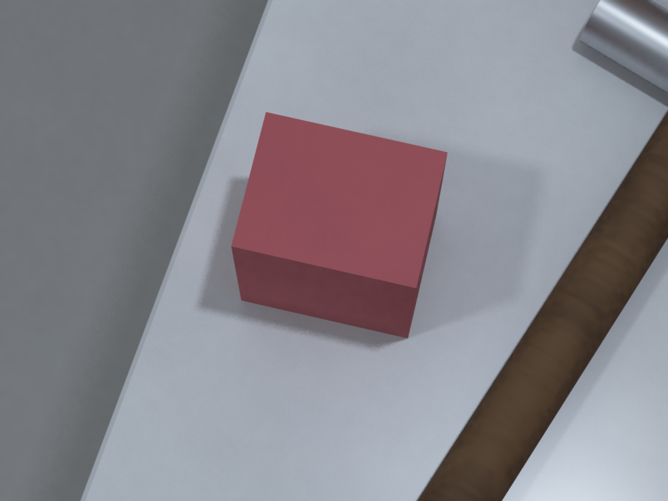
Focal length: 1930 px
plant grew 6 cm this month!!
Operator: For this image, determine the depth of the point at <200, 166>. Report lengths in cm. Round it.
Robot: 157 cm.
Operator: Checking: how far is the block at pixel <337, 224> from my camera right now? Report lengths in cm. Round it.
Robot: 64 cm.
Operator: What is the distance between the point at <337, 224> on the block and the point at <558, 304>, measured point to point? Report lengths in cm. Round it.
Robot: 9 cm.
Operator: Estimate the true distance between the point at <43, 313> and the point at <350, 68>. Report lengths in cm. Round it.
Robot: 84 cm.
